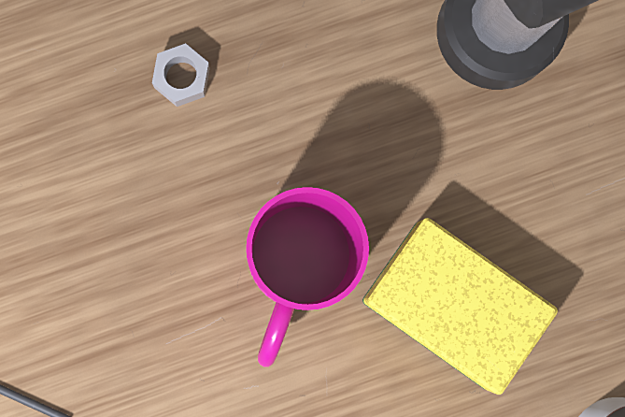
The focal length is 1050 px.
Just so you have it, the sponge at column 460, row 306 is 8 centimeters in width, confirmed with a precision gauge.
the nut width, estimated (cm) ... 5
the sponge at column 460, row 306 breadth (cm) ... 8
